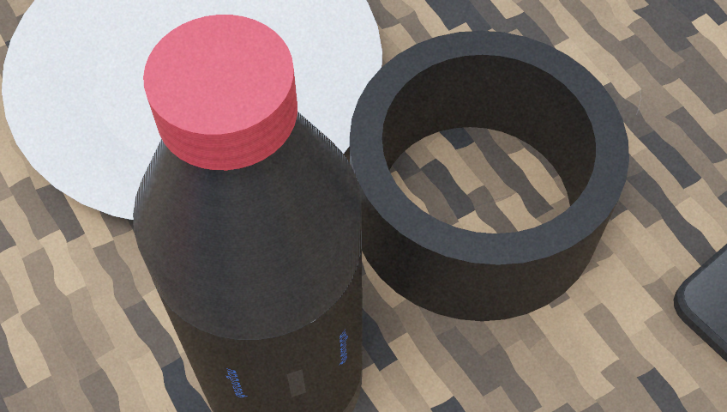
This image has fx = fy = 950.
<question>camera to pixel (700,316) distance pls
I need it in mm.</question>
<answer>347</answer>
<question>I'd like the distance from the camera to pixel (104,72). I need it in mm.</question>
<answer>407</answer>
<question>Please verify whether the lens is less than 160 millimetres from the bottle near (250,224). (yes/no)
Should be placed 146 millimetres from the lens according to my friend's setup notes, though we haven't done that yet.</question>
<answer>no</answer>
